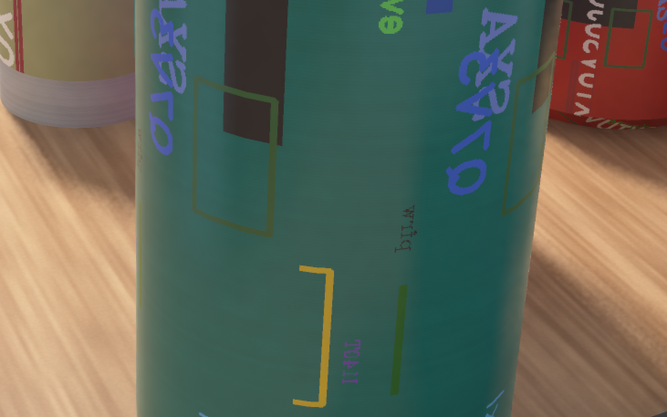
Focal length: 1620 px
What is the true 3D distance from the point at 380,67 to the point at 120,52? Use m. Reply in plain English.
A string stretched from the point at 380,67 to the point at 120,52 would measure 0.218 meters.

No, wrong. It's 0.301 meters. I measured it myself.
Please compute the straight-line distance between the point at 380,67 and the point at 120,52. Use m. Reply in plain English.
Measured point to point, the point at 380,67 and the point at 120,52 are 0.301 meters apart.

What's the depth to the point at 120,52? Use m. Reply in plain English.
Measured from the camera, the point at 120,52 is 0.64 meters away.

